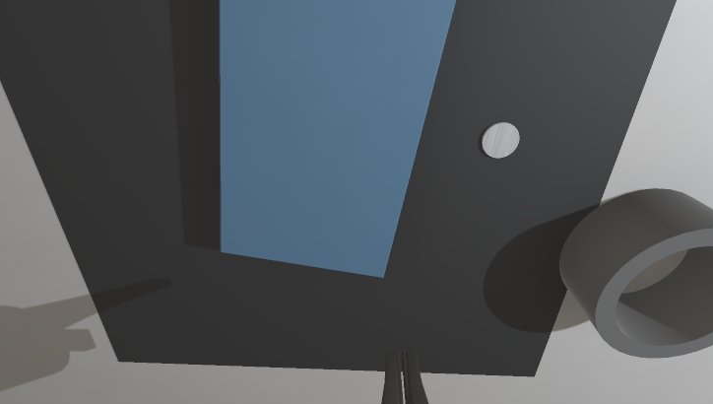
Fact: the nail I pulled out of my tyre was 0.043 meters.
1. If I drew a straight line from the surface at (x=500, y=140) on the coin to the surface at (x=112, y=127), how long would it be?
around 0.232 meters
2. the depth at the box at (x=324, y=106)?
around 0.182 meters
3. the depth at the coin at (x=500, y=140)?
around 0.212 meters
